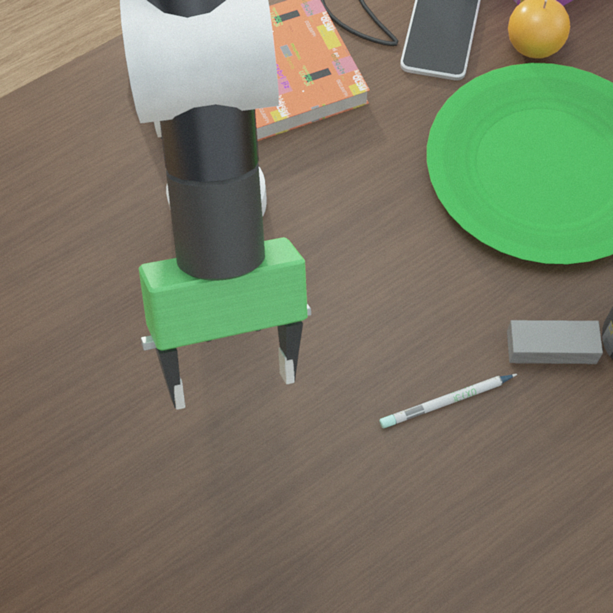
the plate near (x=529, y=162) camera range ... 41.8 inches
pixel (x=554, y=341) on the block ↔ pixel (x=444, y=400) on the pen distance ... 4.6 inches
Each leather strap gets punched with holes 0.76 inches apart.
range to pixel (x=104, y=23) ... 81.8 inches
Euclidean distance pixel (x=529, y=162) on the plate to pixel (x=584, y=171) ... 2.2 inches
